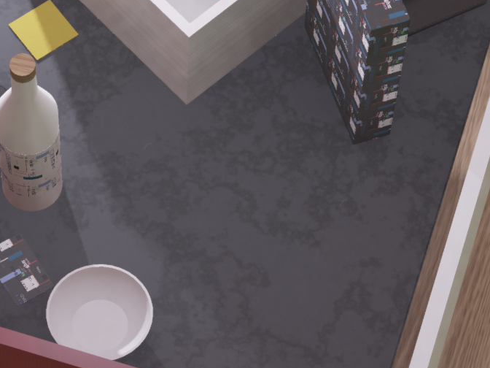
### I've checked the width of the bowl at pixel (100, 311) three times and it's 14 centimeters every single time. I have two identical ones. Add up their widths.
28 centimeters

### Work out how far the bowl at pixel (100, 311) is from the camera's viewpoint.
343 centimeters

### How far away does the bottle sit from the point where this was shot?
332 centimeters

